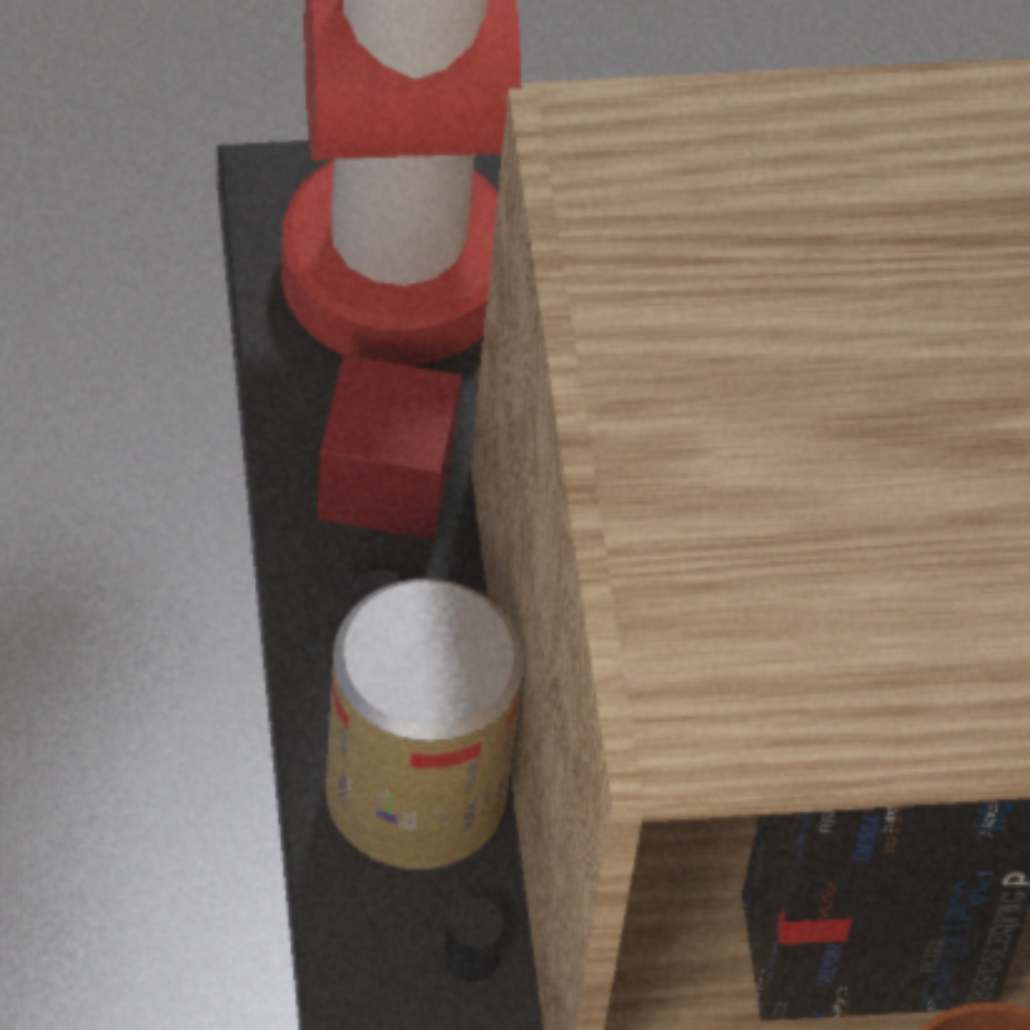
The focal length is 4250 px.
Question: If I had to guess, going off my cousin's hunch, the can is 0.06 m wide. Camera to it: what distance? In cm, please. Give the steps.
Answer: True span ≈ 7.1 cm
Opposite edges: (331, 717), (514, 730)
Span in the image = √((514 − 331)² + (730 − 717)²) = 183 px
Distance = focal length × true span ÷ span in the image = 4250 × 7.1 ÷ 183 = 164.9 cm
